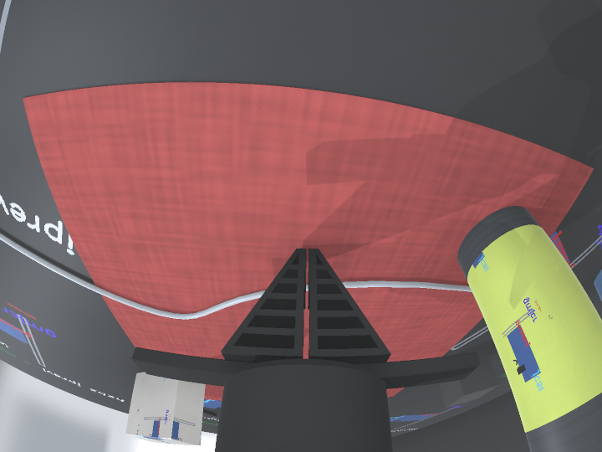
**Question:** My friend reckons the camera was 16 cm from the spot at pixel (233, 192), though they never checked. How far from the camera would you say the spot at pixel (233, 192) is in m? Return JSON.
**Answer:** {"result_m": 0.116}

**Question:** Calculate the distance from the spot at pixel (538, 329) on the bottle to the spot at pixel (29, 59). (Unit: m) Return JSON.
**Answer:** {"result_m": 0.225}

